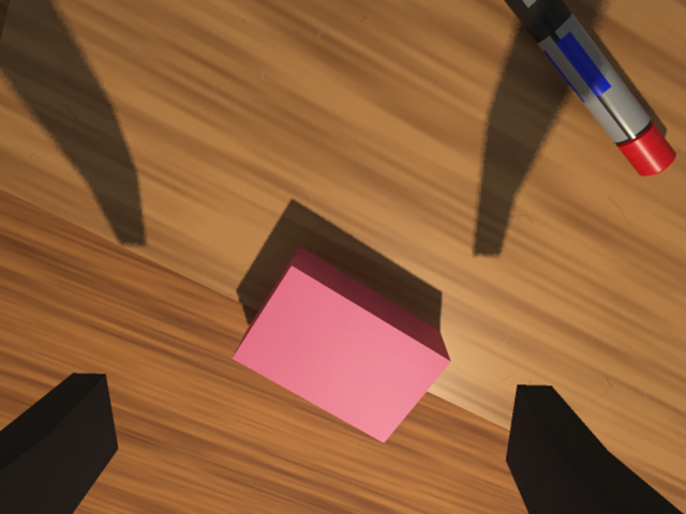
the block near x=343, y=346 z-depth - 14 cm
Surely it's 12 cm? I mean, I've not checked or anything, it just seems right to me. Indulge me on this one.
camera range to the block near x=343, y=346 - 14 cm
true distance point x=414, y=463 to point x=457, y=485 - 2 cm
